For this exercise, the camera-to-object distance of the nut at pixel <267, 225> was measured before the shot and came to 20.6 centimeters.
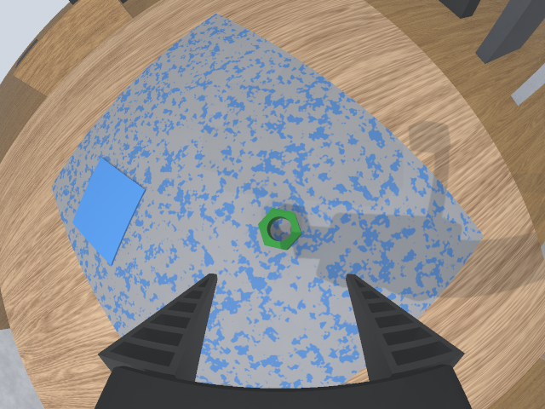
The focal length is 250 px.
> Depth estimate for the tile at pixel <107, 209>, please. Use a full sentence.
Seen from the camera, the tile at pixel <107, 209> lies at a depth of 25.3 centimeters.
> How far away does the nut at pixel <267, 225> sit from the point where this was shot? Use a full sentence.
In camera coordinates, the nut at pixel <267, 225> has a depth of 20.6 centimeters.
